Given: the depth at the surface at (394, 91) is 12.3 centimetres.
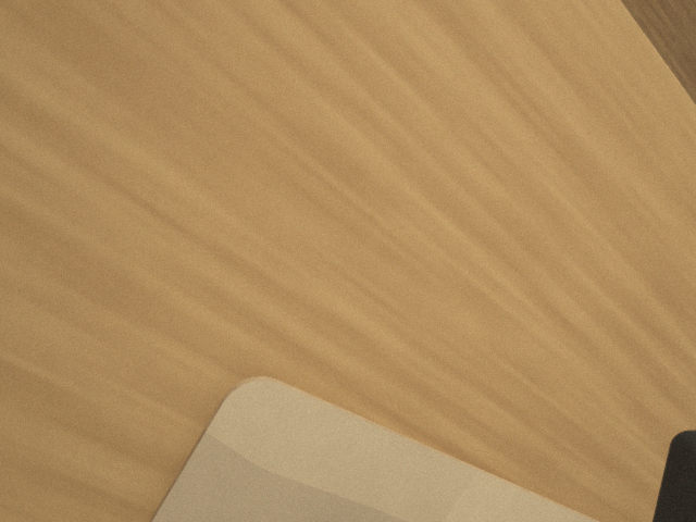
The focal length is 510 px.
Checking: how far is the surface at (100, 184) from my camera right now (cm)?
10.8
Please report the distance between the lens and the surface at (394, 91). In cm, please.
12.3
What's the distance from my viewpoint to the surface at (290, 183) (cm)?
12.1
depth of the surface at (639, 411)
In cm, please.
17.4
